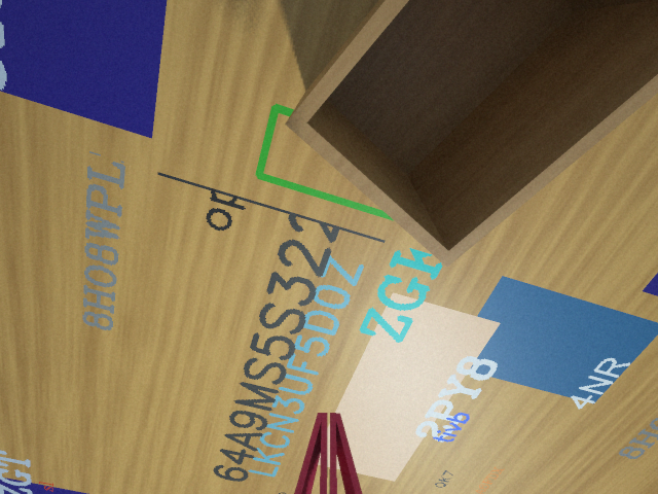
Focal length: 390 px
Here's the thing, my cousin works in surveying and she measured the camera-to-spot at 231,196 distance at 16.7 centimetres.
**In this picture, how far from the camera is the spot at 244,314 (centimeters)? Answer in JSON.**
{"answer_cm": 19.6}

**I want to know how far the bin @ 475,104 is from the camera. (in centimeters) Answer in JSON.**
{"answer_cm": 14.6}

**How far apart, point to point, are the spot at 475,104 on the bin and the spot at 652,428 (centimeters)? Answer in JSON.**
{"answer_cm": 22.9}

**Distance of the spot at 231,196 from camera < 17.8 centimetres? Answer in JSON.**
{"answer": true}

